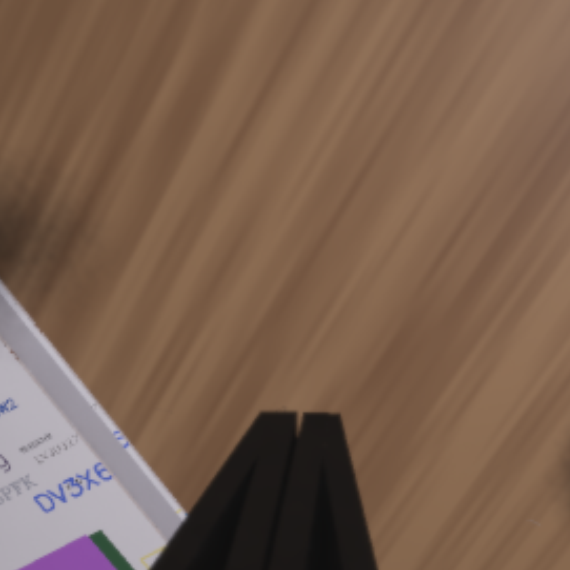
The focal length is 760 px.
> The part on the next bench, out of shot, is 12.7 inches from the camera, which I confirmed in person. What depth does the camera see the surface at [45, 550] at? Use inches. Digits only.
8.2
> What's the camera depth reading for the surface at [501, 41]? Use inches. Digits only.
6.2
